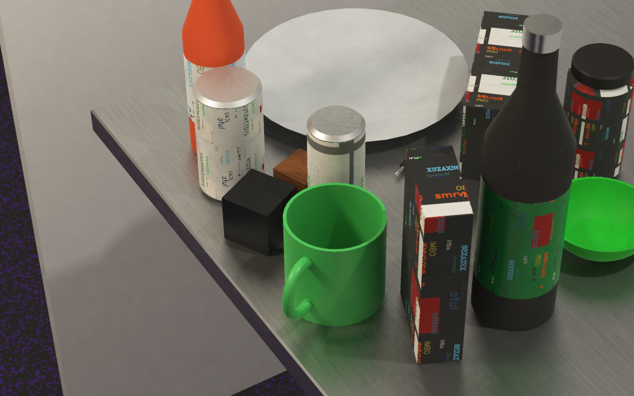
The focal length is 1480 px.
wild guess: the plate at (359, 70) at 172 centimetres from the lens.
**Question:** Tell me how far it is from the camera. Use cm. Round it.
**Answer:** Looks like 160 centimetres.

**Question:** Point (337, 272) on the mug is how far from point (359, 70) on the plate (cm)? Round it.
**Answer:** 39 centimetres or so.

